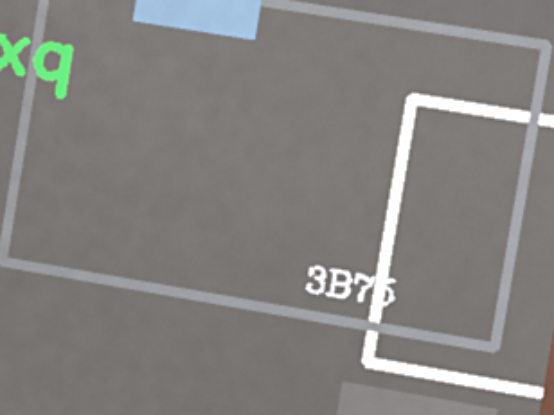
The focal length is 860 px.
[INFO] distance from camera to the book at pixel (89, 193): 14.8 centimeters
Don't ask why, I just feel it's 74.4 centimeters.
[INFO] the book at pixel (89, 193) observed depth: 14.8 centimeters
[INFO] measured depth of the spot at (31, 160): 14.8 centimeters
